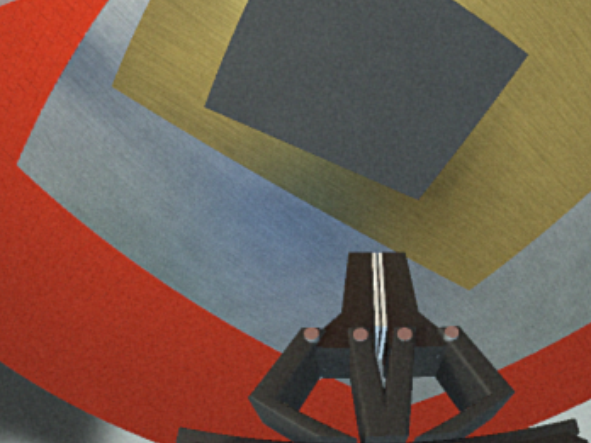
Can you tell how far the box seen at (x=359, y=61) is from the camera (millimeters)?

289 millimetres.

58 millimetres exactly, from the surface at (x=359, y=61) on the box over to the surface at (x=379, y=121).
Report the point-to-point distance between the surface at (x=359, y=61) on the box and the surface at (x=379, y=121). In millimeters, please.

I get 58 millimetres.

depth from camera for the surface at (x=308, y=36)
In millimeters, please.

That's 277 millimetres.

